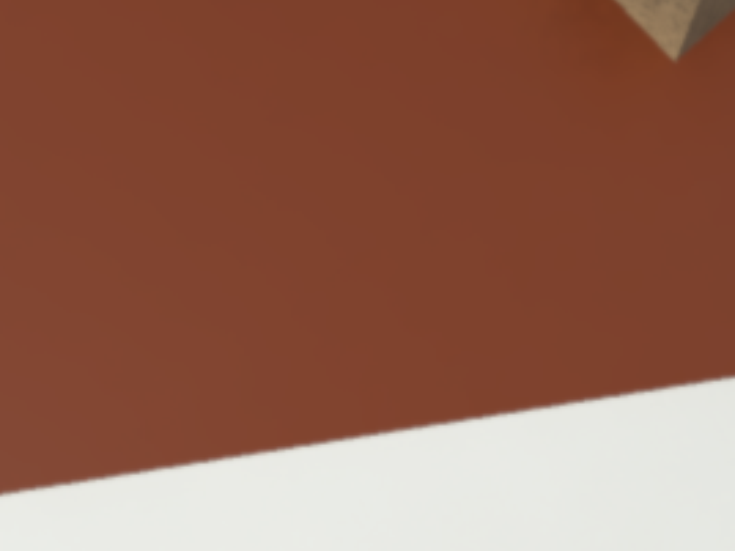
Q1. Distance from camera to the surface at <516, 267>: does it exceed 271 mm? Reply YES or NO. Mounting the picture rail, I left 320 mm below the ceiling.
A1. NO

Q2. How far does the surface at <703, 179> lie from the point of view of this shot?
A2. 233 mm

